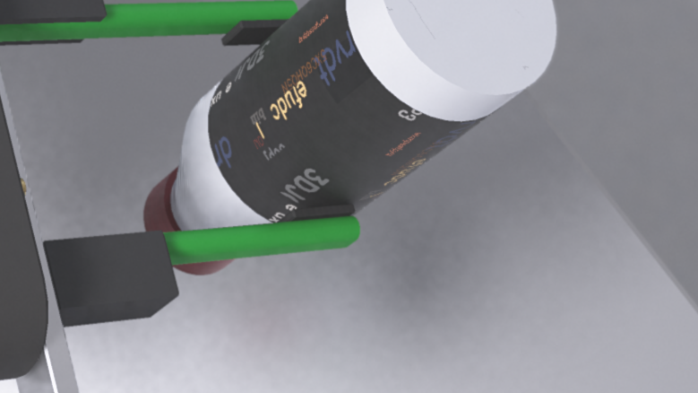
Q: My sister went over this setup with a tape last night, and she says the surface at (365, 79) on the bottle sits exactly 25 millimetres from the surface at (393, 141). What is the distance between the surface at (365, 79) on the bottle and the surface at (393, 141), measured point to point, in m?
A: 0.025 metres
